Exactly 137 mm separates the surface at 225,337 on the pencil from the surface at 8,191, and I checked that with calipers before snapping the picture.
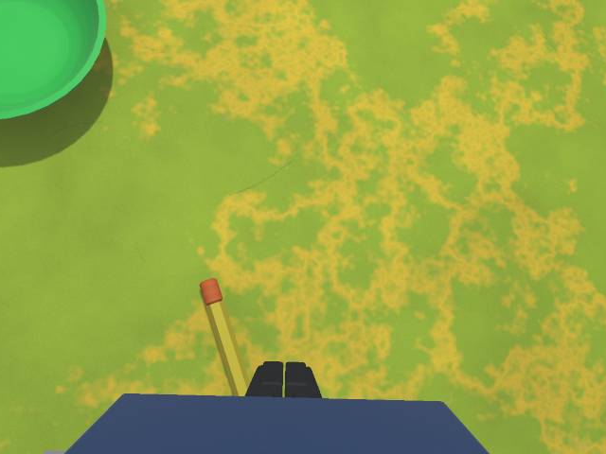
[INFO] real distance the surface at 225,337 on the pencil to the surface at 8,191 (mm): 137
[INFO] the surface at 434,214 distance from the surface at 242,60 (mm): 146
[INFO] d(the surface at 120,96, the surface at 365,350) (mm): 196
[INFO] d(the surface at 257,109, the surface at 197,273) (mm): 101
